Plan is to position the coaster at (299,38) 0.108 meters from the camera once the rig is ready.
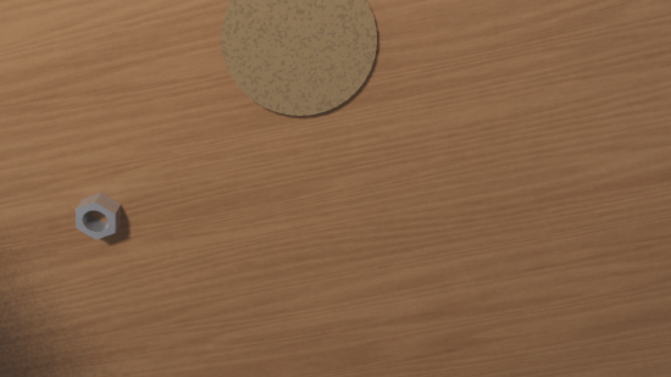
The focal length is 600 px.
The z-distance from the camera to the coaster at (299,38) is 0.344 meters.
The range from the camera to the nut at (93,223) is 0.398 meters.
